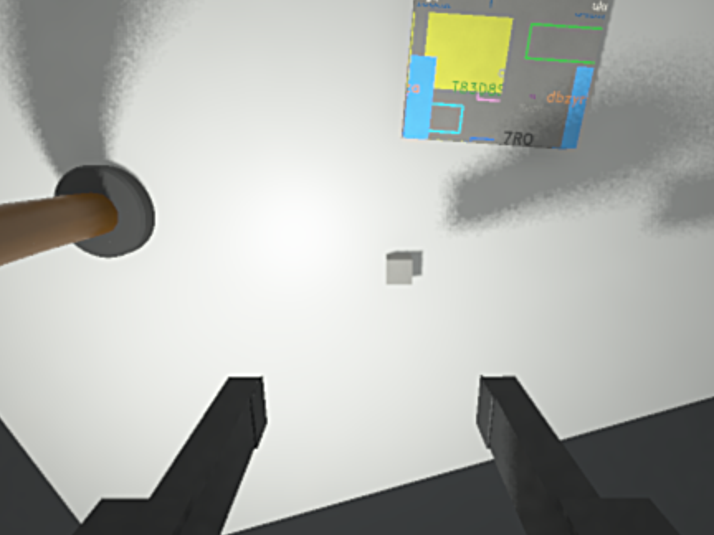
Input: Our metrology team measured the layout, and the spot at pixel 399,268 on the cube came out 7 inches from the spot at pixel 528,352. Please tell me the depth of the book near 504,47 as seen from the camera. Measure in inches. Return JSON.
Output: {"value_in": 12.1}
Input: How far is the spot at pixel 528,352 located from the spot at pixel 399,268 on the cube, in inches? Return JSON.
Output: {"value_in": 7}
